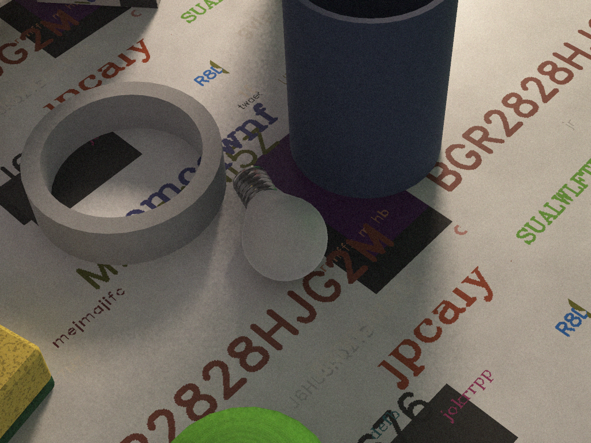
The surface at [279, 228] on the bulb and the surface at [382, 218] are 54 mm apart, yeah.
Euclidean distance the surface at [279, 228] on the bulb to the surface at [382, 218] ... 54 mm
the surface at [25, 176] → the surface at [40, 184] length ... 7 mm
